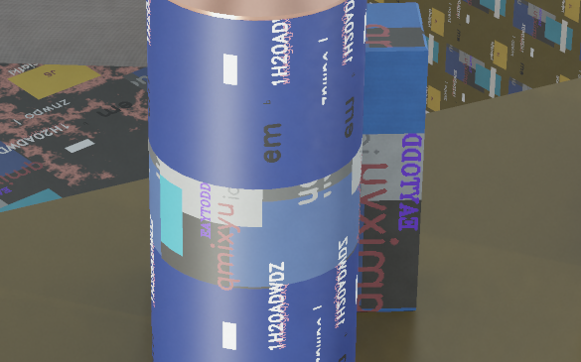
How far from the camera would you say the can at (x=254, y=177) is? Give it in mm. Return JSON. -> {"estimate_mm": 623}
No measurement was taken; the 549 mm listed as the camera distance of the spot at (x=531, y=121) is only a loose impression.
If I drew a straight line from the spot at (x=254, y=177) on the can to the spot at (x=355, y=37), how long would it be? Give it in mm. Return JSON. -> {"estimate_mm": 41}
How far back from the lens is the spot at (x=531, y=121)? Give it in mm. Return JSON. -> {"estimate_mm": 821}
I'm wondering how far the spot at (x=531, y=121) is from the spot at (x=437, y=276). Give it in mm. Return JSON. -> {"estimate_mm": 95}
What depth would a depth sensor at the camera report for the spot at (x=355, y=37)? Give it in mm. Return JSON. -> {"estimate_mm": 619}
